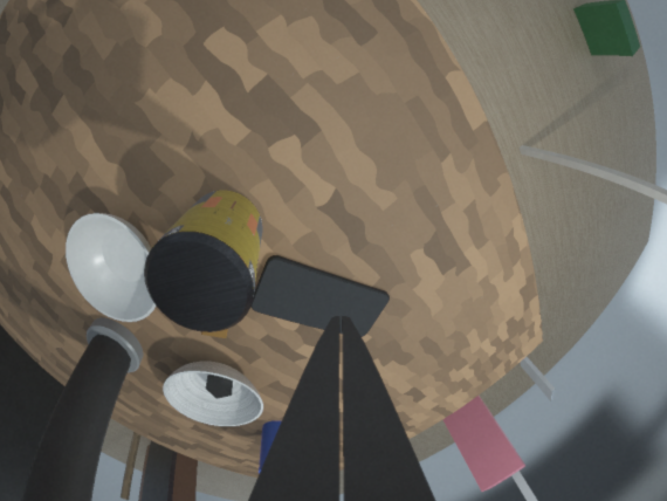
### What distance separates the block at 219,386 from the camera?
29.7 centimetres

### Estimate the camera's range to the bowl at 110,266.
22.8 centimetres

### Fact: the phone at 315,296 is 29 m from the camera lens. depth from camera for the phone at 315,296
Roughly 28.7 centimetres. The 29 m figure must have the wrong number or unit.

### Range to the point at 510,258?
33.6 centimetres

